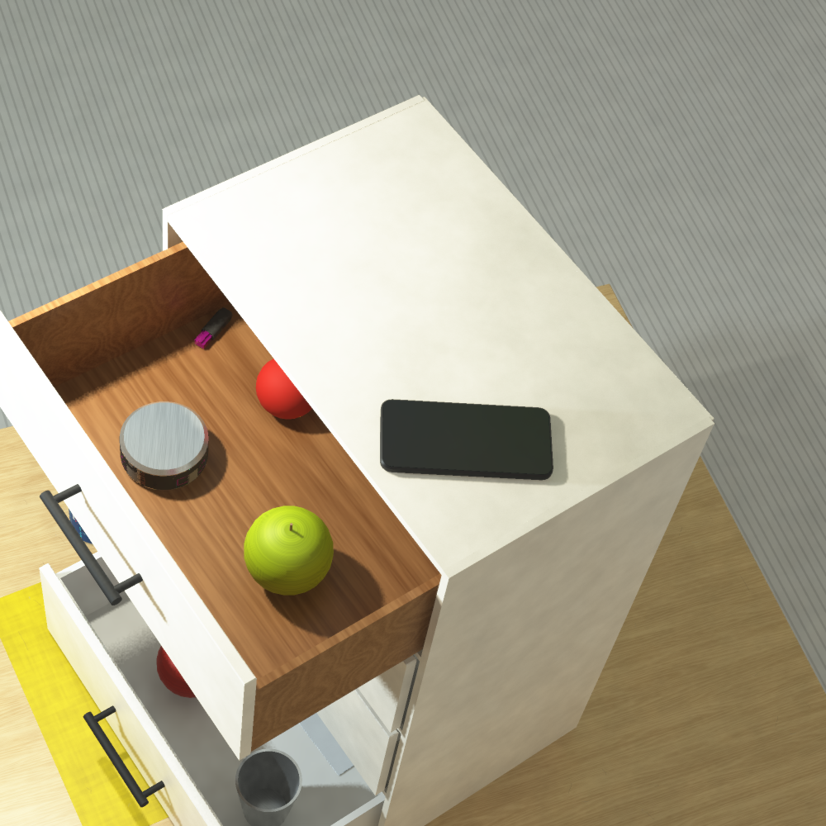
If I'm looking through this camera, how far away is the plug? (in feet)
5.9 feet
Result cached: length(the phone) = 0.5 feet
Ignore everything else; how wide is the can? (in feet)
0.3 feet
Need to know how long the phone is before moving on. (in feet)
0.5 feet
